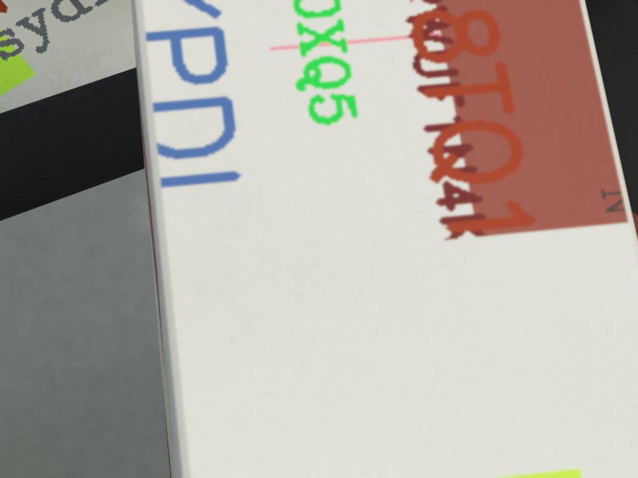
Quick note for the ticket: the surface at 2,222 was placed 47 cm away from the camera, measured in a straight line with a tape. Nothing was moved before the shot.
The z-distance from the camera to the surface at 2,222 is 47 cm.
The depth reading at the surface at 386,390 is 18 cm.
